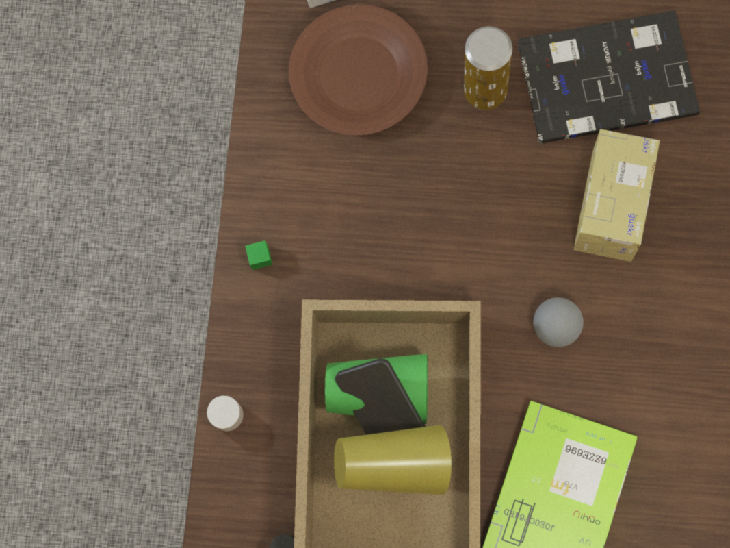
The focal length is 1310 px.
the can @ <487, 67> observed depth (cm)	146
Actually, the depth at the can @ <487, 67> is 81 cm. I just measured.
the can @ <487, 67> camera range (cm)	81
